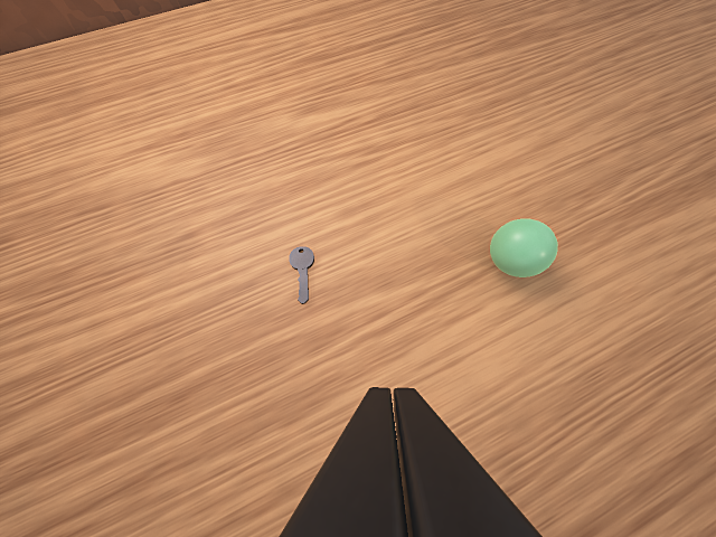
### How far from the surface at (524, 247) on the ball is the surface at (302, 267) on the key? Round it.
0.16 m

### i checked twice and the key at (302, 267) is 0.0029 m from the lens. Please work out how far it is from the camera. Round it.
Roughly 0.22 m. The 0.0029 m figure must have the wrong number or unit.

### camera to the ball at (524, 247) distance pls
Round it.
0.19 m

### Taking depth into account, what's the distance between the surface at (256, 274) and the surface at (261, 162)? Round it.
0.12 m

